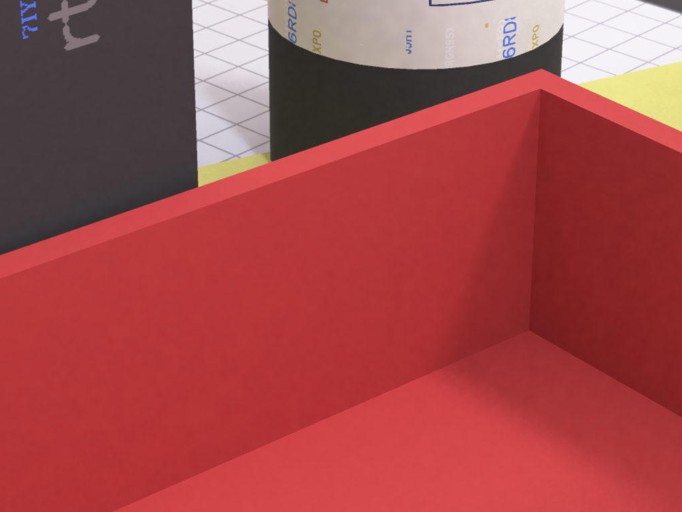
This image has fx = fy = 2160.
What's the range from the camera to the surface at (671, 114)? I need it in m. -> 0.593
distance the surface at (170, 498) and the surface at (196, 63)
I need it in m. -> 0.229
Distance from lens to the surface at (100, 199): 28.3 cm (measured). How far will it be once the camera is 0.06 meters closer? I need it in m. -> 0.223
